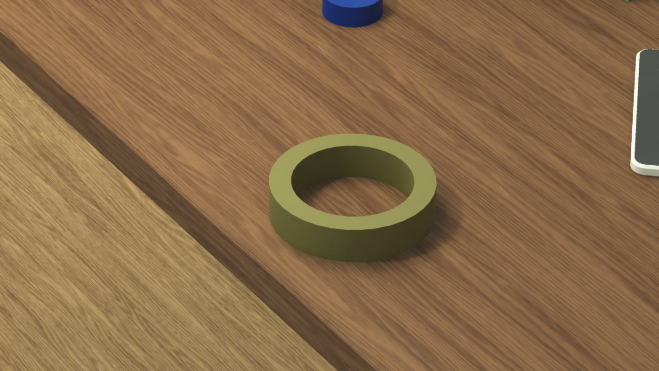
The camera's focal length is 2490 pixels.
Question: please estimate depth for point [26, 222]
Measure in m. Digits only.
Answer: 3.11

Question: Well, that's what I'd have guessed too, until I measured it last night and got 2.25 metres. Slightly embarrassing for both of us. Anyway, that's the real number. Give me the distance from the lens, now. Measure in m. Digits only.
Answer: 2.25

